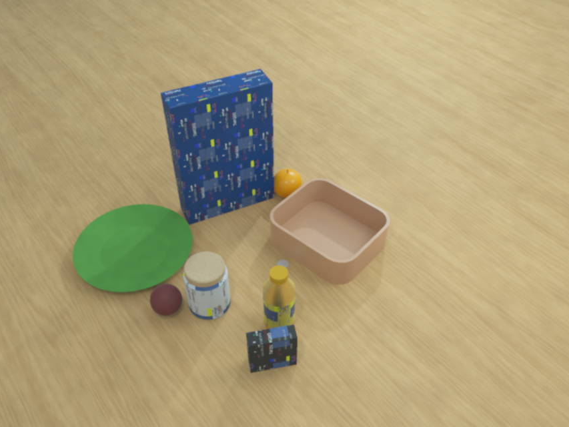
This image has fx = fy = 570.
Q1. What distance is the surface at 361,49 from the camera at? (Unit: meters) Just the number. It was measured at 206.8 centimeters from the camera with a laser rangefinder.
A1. 2.068

